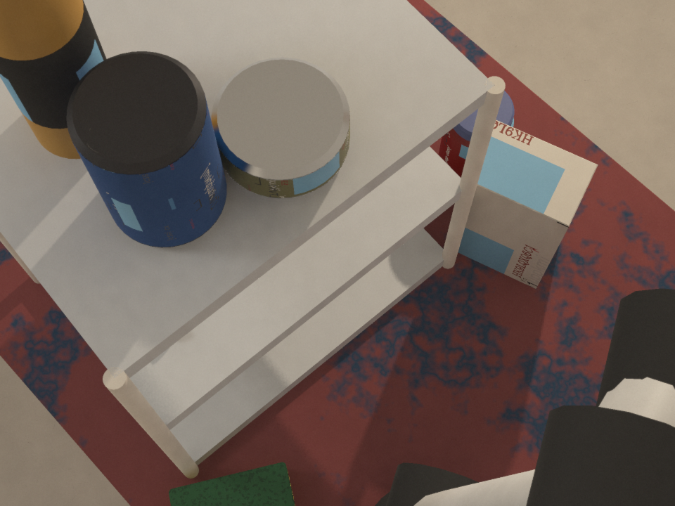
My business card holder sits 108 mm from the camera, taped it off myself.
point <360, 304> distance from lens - 928 mm
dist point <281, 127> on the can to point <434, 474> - 292 mm
